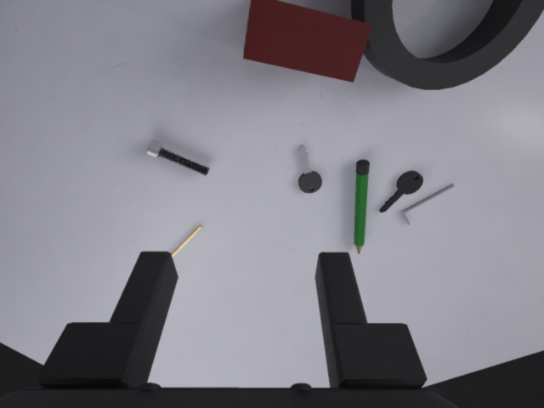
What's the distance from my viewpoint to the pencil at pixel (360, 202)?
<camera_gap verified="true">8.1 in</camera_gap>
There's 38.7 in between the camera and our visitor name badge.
8.1 in
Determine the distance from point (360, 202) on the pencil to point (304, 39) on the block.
about 4.6 in
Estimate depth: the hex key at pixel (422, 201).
about 8.5 in
